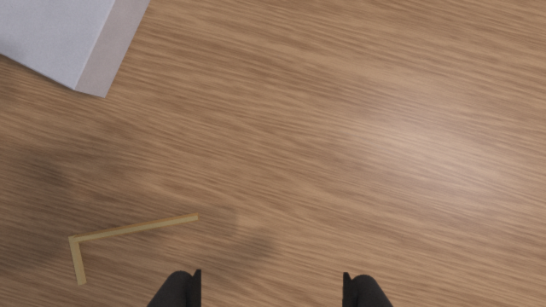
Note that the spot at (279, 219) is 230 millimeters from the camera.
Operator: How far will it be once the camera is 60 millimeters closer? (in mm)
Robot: 170
